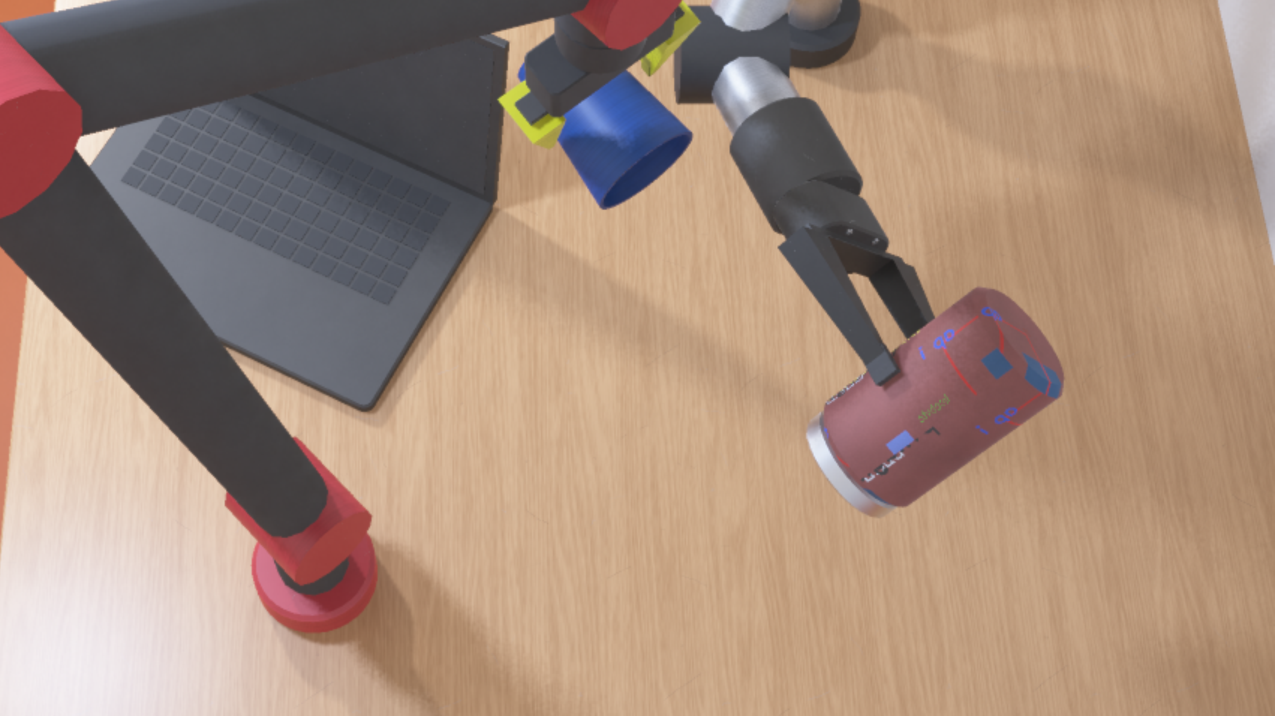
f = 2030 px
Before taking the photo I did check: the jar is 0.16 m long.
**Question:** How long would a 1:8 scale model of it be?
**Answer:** 0.02 m

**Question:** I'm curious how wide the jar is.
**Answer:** 0.08 m

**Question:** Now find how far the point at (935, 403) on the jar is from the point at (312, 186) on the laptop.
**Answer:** 0.66 m

